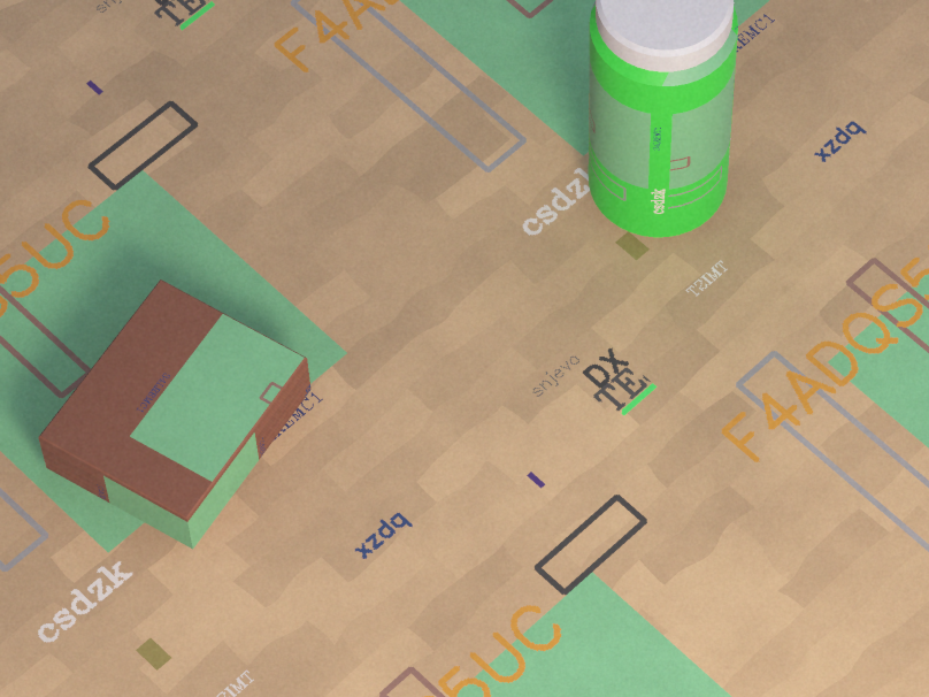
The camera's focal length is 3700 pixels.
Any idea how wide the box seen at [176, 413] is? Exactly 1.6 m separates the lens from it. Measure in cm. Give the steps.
Distance from the camera = 160.0 cm (given)
Edge pixels: (100, 356), (252, 468)
Size in the image = sqrt((252 - 100)**2 + (468 - 356)**2) = 189 px
True size = distance from the camera * size in the image / focal length = 160.0 * 189 / 3700 = 8.2 cm
